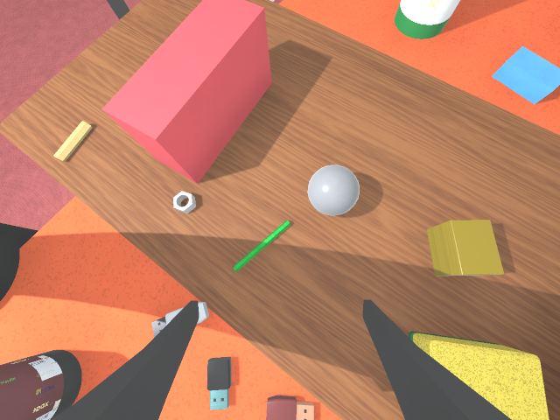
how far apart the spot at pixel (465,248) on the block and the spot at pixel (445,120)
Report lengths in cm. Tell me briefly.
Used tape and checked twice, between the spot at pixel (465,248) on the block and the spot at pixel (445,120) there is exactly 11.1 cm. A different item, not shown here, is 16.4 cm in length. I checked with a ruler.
11.1 cm

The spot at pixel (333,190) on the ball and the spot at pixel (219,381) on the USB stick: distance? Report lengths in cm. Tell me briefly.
I get 13.1 cm.

